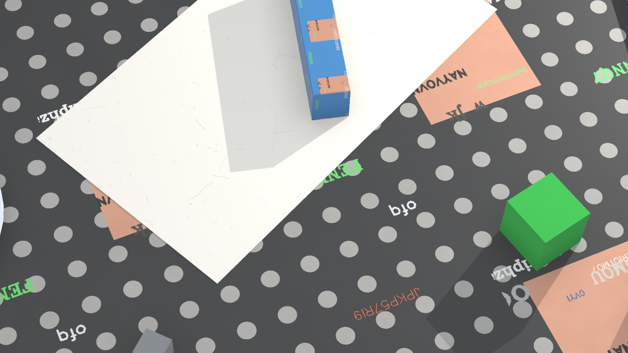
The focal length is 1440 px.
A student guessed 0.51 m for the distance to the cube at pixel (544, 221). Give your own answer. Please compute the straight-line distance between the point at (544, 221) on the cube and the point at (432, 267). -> 0.12 m
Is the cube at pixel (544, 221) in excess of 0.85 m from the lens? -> yes
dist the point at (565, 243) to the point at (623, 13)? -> 0.31 m
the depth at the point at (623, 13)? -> 1.55 m
